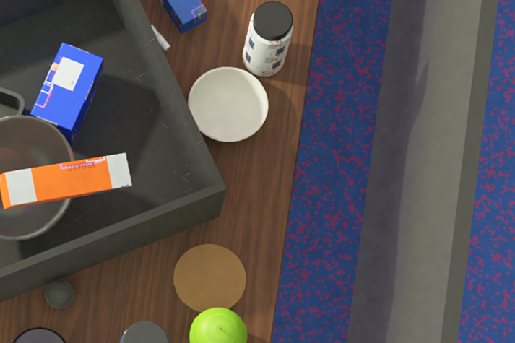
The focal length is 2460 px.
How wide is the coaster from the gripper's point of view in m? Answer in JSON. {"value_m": 0.1}
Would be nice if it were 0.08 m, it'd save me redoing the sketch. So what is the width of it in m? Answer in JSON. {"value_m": 0.1}
